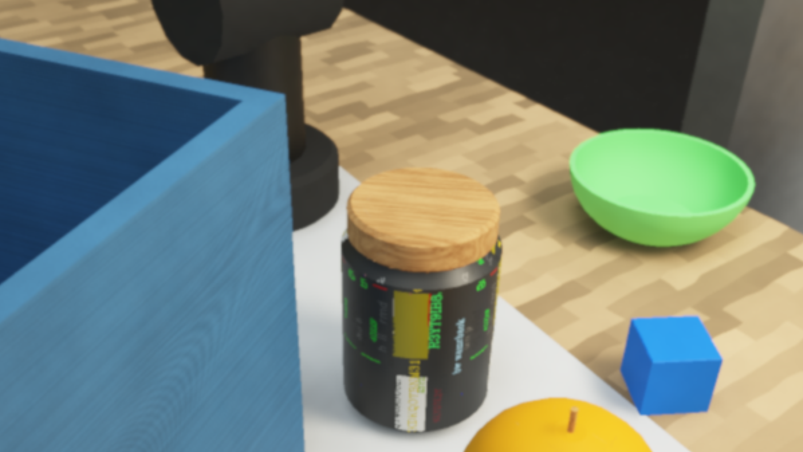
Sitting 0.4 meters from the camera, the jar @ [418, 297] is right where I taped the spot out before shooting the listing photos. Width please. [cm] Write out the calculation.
Distance = 40.0 cm (your figure)
Edges: (342, 299), (496, 299)
Span in pixels = 496 − 342 = 154 px
Focal length ≈ 950 px
Actual span = distance × span in pixels ÷ focal length = 40.0 × 154 ÷ 950 = 6.5 cm
